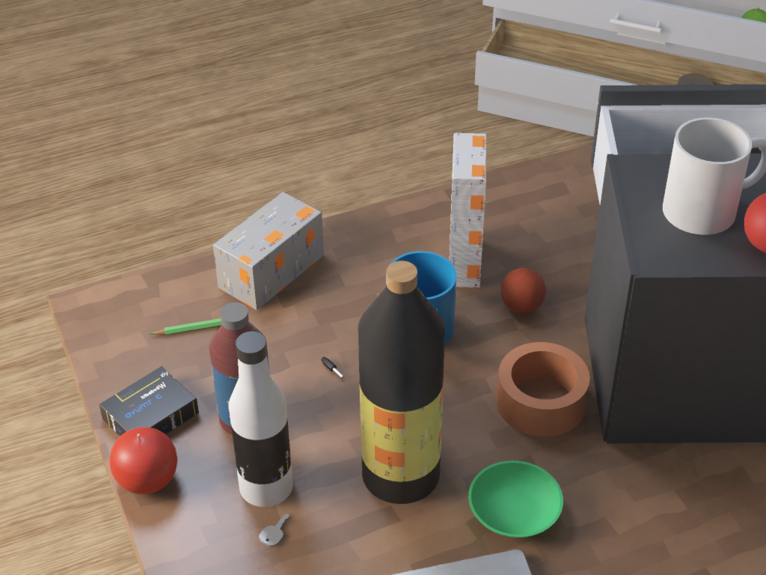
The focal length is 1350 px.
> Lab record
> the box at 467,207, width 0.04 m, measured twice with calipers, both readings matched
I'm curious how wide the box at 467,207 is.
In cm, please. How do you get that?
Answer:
Physical span = 4.0 cm (your figure)
There's nothing to calculate: the width is 4.0 cm.
